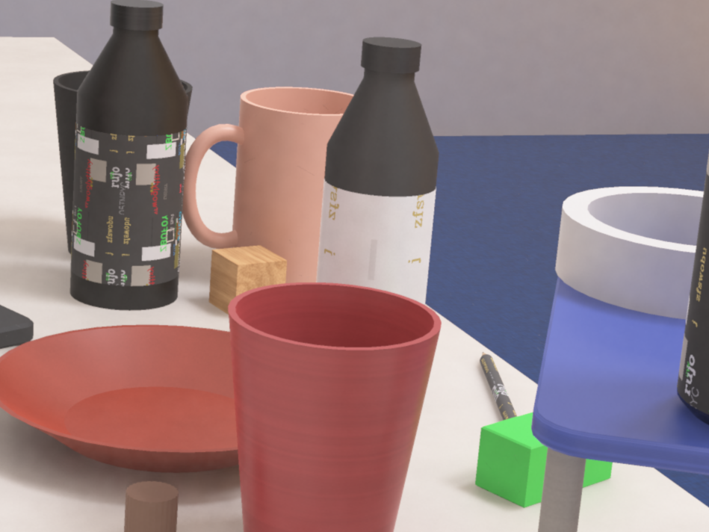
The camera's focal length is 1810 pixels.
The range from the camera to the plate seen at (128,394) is 36 inches.
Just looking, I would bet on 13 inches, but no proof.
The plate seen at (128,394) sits 36 inches from the camera.
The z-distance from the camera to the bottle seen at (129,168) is 40 inches.
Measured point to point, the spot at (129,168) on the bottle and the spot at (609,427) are 22 inches apart.
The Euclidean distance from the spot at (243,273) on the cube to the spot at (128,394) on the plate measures 6 inches.
